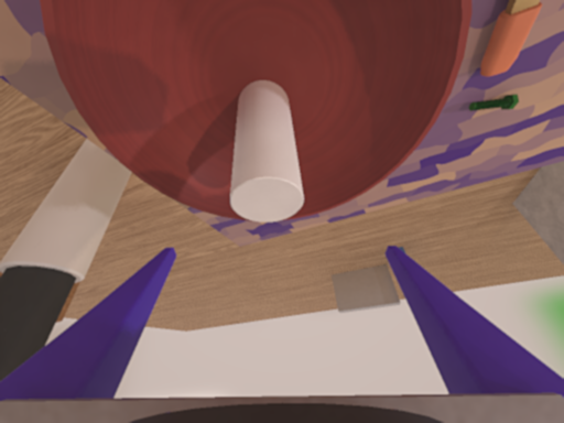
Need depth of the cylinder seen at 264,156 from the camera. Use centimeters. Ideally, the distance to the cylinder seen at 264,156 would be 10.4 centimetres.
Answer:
9.4
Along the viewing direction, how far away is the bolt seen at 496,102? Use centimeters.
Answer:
15.3
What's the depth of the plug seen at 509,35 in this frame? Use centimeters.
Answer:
11.8
